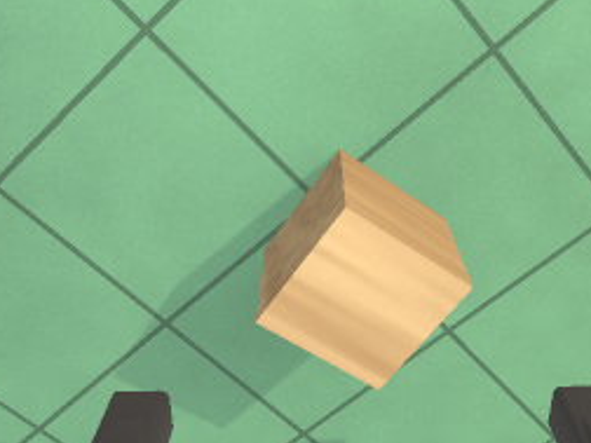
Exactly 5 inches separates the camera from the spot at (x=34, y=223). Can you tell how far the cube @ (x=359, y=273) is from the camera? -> That's 4 inches.
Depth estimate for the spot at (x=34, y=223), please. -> The depth is 5 inches.
